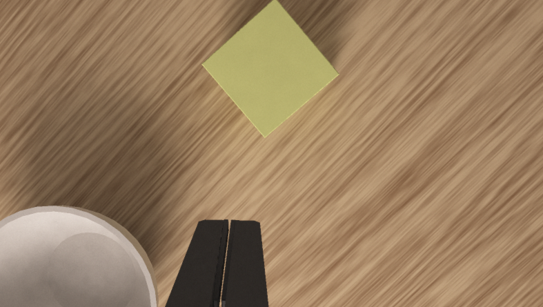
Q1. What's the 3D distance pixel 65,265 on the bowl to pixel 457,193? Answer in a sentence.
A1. The distance from pixel 65,265 on the bowl to pixel 457,193 is 9.3 in.

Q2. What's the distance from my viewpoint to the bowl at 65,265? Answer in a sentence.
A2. Measured from the camera, the bowl at 65,265 is 10.3 in away.

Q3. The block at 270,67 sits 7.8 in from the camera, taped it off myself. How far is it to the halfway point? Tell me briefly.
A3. It works out to 3.9 in.

